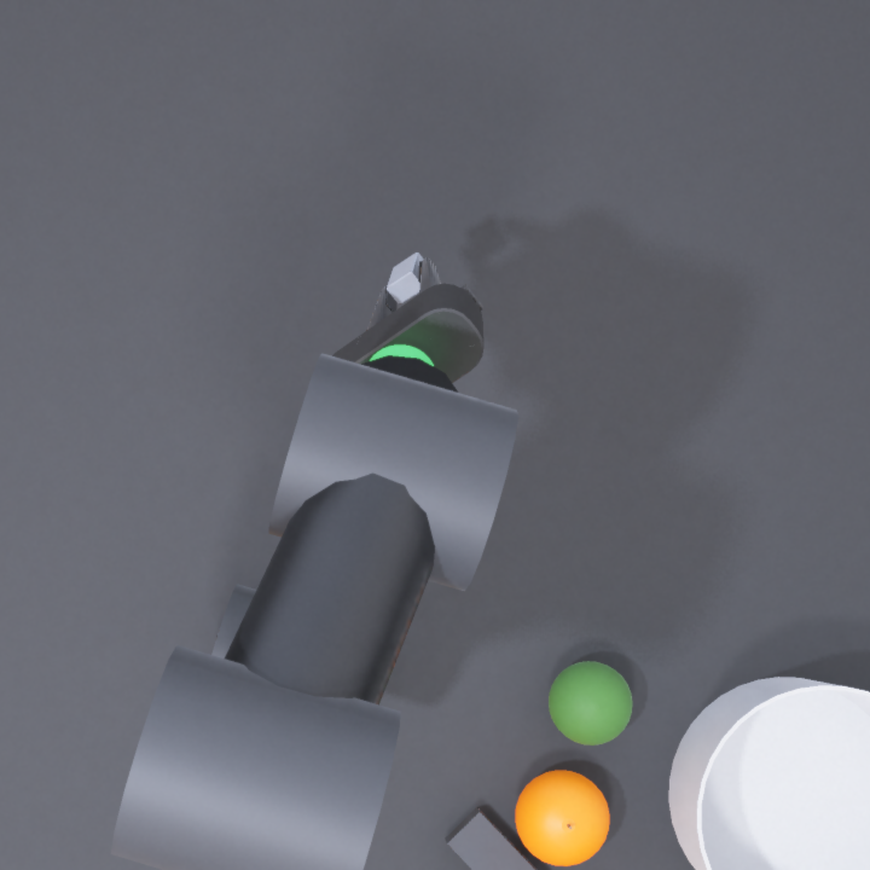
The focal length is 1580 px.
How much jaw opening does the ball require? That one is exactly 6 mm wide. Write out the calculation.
6 mm can't be right, so I'll go by the picture.
Distance ≈ 125.1 cm
Edge pixels: (552, 684), (627, 721)
Span in the image = √((627 - 552)² + (721 - 684)²) = 84 px
Real span = distance · span in the image / focal length = 125.1 · 84 / 1580 = 6.7 cm
